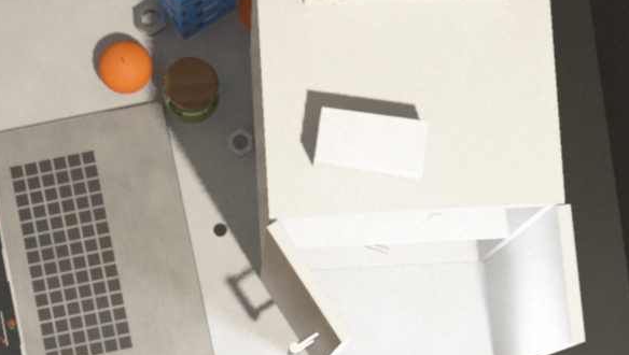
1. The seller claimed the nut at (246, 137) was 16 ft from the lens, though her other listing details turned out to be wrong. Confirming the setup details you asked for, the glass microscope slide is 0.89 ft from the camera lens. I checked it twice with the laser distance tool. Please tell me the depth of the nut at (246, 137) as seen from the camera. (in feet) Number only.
8.4
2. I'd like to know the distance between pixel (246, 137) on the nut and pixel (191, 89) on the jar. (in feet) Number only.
0.4
